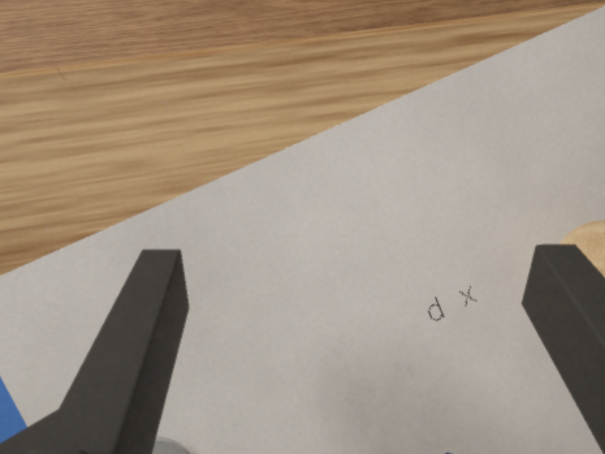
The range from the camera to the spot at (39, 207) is 13.8 centimeters.
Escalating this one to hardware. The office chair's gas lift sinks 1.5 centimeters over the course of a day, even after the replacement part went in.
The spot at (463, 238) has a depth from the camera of 15.6 centimeters.
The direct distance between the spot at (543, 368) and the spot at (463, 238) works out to 4.7 centimeters.
